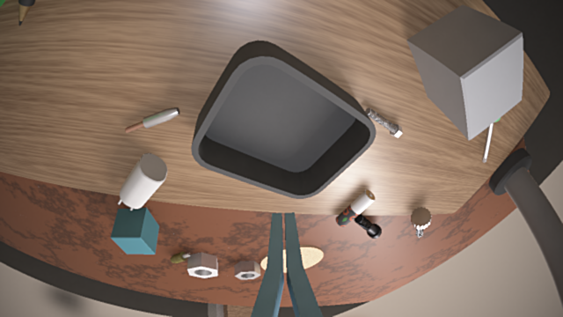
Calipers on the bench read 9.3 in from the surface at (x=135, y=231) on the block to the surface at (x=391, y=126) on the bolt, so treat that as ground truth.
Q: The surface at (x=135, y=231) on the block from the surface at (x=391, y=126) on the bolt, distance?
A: Based on your figure, 9.3 in.
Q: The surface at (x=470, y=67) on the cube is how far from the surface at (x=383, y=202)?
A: It comes to 7.8 in.
